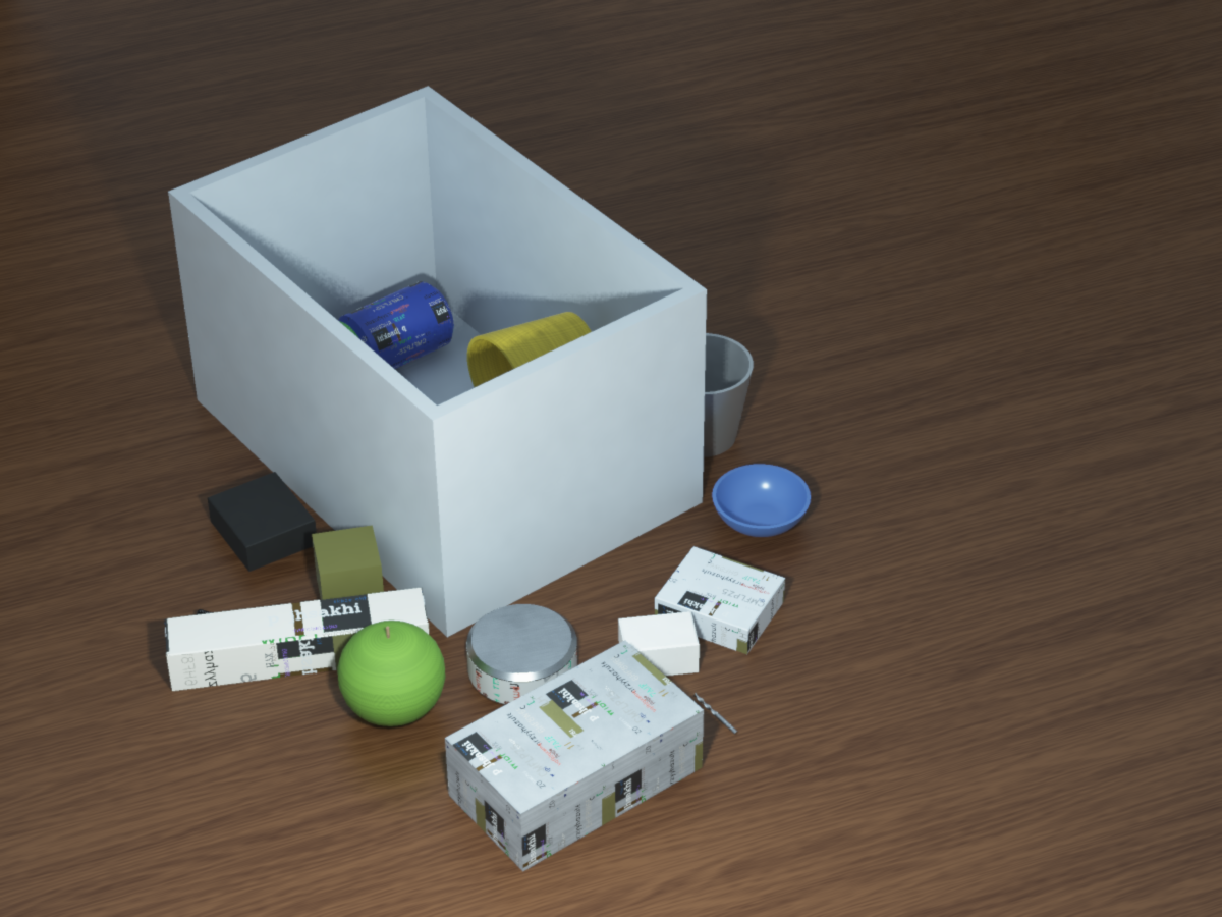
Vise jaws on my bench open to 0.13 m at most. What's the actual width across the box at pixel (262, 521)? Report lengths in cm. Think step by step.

Depth ≈ 212.6 cm
Endpoints: (223, 536), (302, 505)
Size in pixels = √((302 − 223)² + (536 − 505)²) = 85 px
Focal length ≈ 2610 px
Actual size = depth × size in pixels / focal length = 212.6 × 85 / 2610 = 6.9 cm
